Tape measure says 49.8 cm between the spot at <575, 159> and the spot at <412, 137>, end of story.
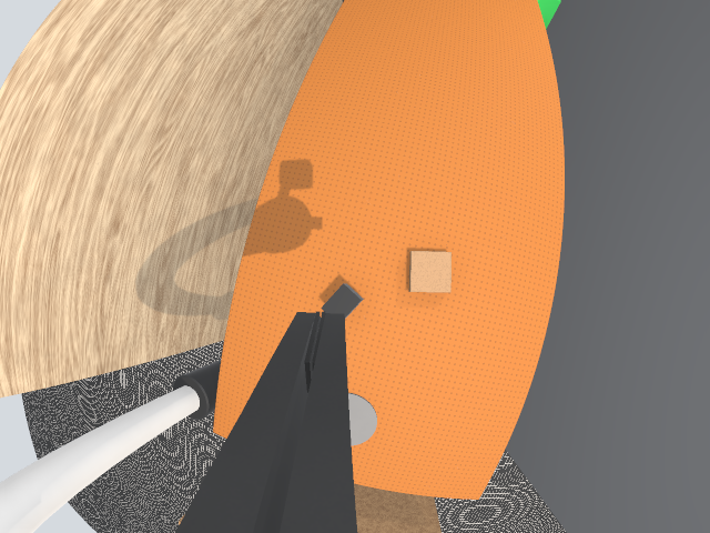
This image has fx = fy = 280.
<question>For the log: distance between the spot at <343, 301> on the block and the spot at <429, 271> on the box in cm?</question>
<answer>11.8</answer>
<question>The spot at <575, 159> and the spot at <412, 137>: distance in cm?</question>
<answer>49.8</answer>
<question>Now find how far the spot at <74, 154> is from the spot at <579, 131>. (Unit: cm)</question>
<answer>106.6</answer>
